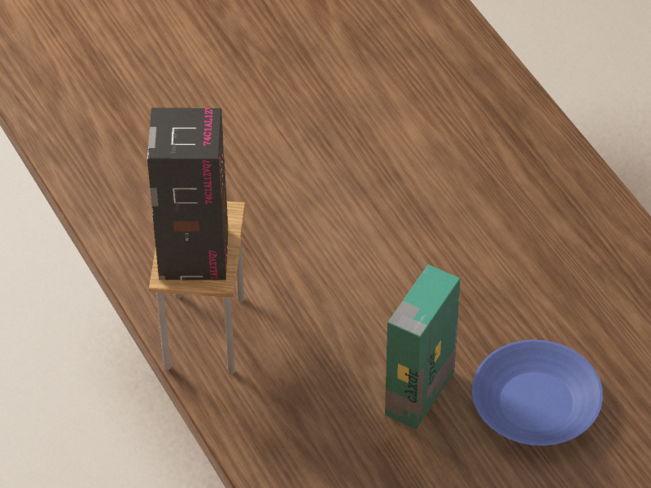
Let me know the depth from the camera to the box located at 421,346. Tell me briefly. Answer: Somewhere near 2.49 meters.
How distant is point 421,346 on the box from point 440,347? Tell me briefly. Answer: My estimate is 0.07 meters.
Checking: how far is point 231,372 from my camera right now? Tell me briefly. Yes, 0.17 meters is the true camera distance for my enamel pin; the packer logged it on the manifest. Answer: Point 231,372 sits about 2.65 meters away.
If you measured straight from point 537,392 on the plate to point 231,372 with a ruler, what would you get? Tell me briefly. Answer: Approximately 0.35 meters.
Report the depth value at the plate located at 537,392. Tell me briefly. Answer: Its depth is about 2.63 meters.
